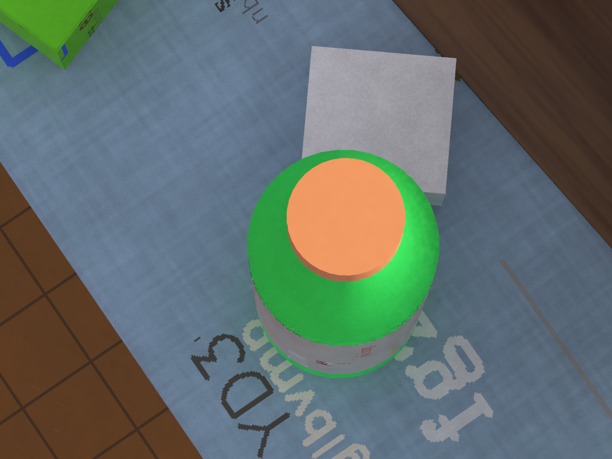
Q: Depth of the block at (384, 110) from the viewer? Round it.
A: 33 in
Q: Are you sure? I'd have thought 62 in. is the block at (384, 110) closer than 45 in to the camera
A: yes
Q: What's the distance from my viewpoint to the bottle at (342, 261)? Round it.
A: 27 in
